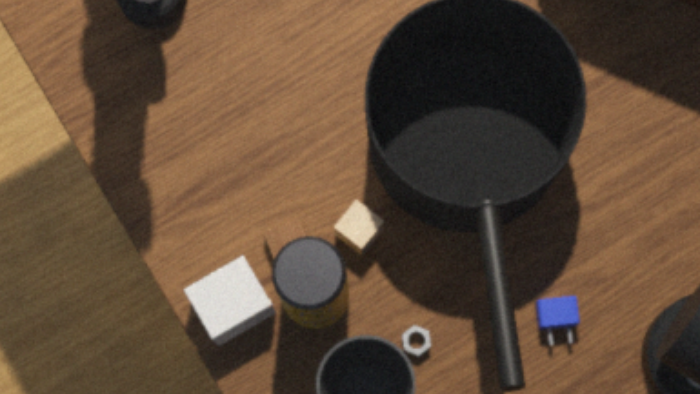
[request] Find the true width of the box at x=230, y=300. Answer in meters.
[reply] Somewhere near 0.063 meters.
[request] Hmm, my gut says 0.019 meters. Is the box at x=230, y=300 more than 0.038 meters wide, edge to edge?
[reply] yes
